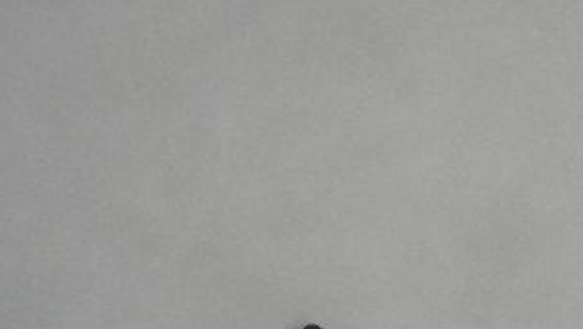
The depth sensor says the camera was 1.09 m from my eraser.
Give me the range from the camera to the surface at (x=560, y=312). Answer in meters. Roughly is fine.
~0.3 m

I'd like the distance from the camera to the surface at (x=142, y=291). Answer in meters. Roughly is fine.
~0.27 m

